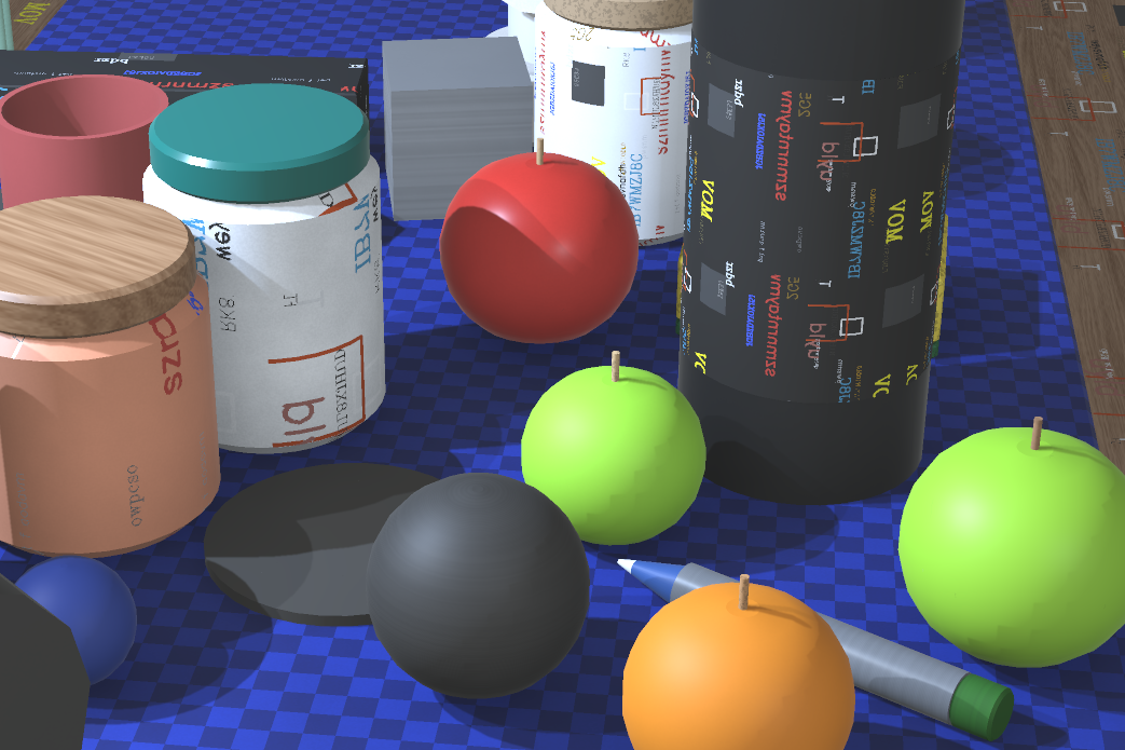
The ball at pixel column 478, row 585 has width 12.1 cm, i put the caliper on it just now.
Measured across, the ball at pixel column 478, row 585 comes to 12.1 cm.
